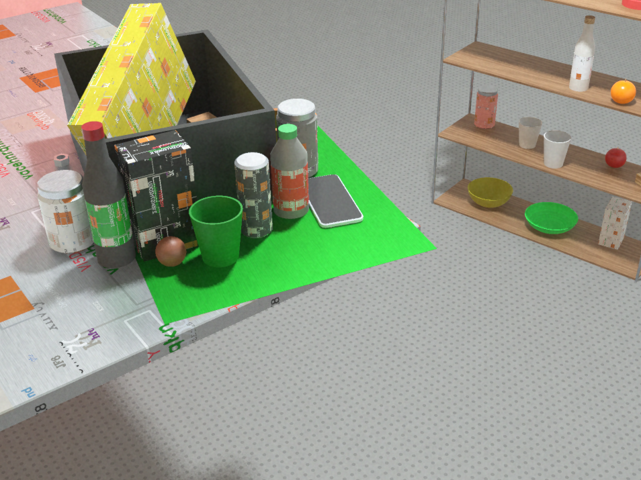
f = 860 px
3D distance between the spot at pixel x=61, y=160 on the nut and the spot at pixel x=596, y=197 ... 7.4 feet
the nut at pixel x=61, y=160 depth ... 5.2 feet
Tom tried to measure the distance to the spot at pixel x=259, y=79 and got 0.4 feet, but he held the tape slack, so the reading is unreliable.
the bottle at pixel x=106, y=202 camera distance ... 4.1 feet
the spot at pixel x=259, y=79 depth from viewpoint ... 13.9 feet
